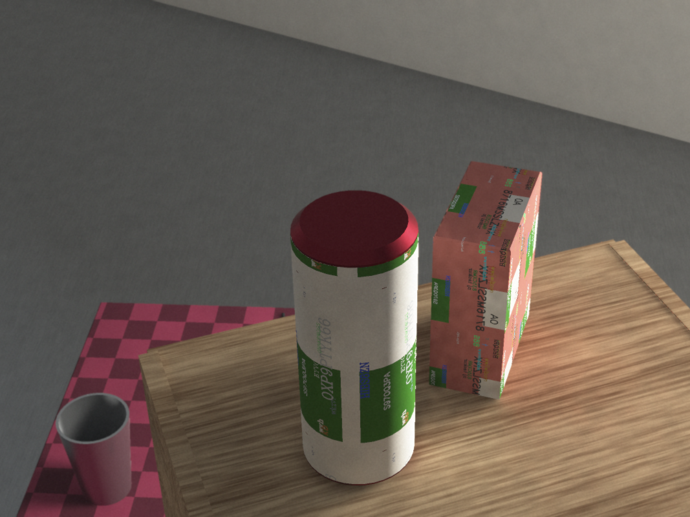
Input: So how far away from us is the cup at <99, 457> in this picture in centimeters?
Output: 119.3
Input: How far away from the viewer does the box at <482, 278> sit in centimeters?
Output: 54.1
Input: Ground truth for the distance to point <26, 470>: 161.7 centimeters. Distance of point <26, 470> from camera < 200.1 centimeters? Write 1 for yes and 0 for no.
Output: 1
